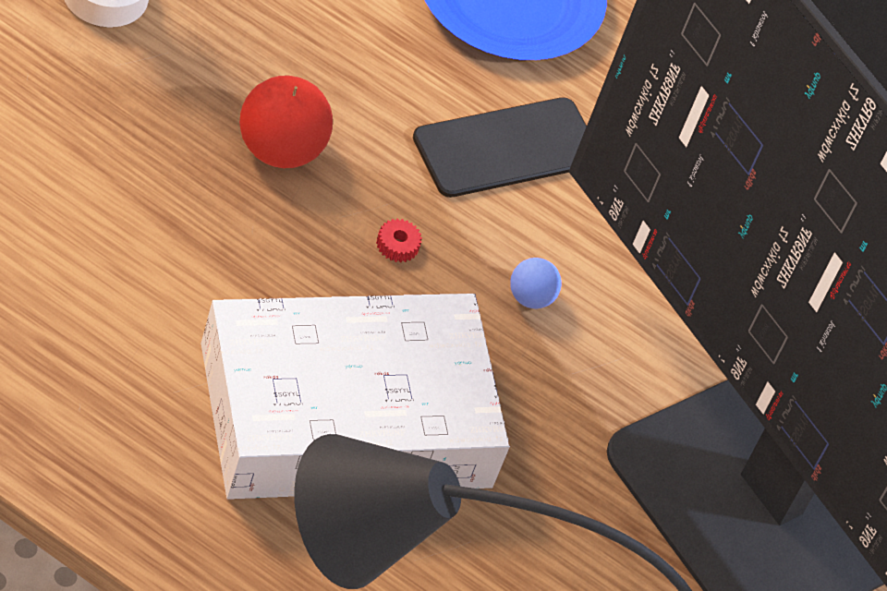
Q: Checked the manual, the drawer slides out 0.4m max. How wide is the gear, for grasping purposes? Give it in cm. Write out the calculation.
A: Depth ≈ 278.3 cm
Edges: (378, 233), (419, 247)
Apparent size = √((419 - 378)² + (247 - 233)²) = 43 px
Focal length ≈ 3310 px
Real size = depth · apparent size / focal length = 278.3 · 43 / 3310 = 3.6 cm
